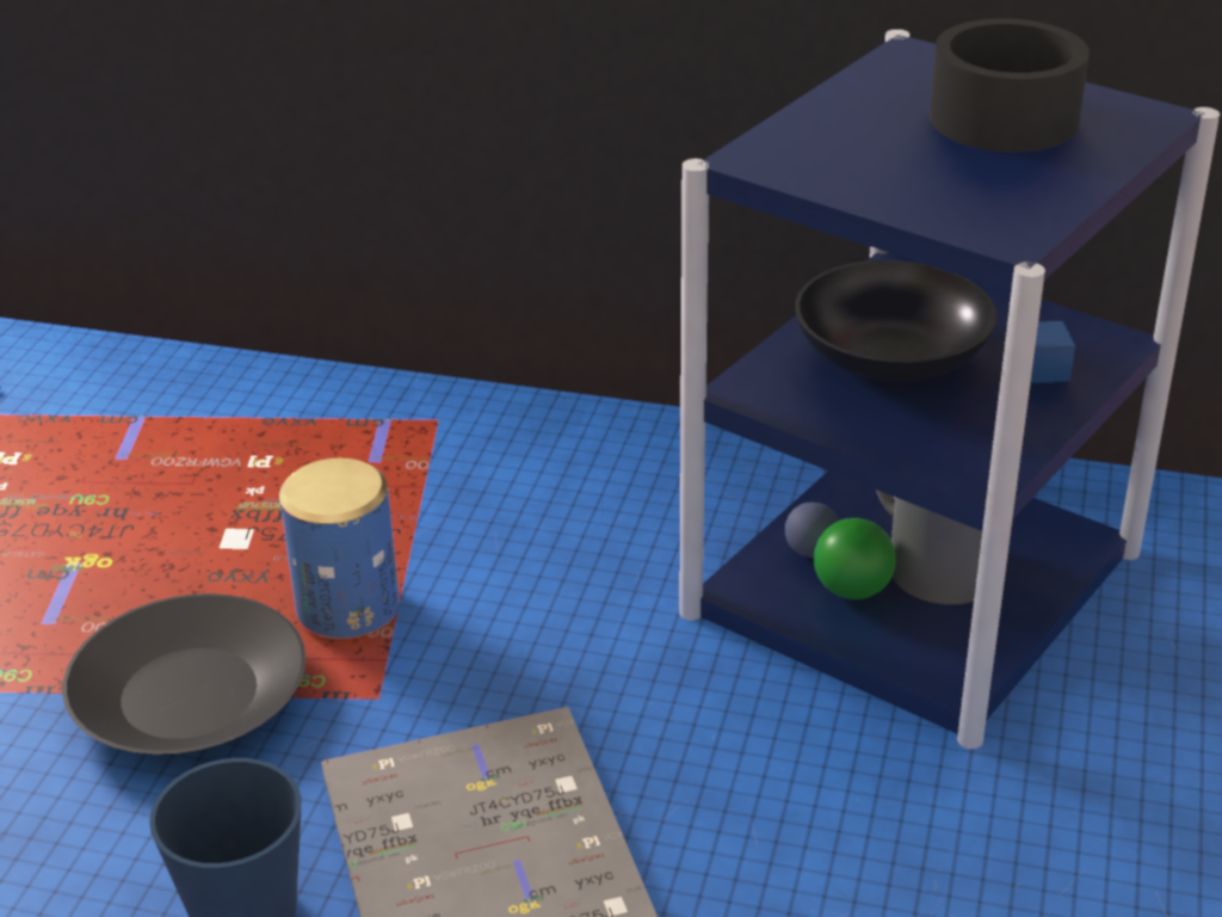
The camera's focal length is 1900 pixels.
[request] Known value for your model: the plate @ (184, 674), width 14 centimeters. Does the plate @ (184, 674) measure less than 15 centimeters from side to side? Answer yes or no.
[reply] yes
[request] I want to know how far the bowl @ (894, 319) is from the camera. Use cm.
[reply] The depth is 115 centimeters.
